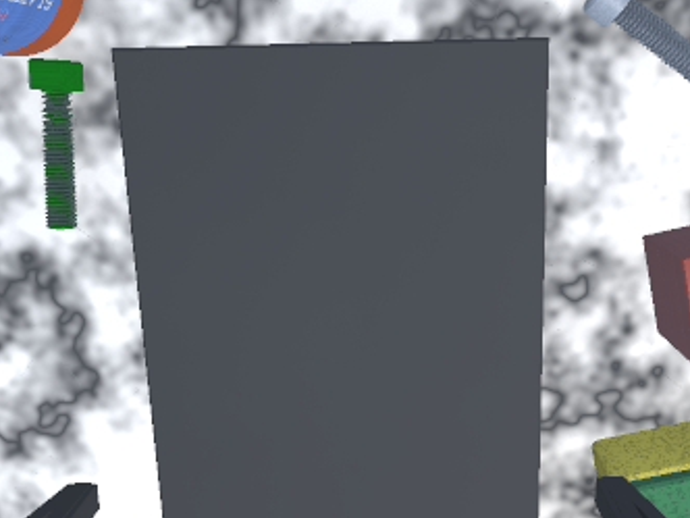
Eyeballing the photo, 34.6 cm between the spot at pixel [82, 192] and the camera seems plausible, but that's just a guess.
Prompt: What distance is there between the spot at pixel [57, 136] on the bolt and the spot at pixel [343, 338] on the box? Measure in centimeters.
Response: approx 12.1 cm

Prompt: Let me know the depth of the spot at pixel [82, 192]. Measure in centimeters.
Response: Depth: 25.3 cm.

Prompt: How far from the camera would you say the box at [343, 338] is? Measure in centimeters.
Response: About 19.3 cm from the camera.

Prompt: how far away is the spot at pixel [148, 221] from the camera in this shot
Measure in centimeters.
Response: Its depth is about 19 cm.

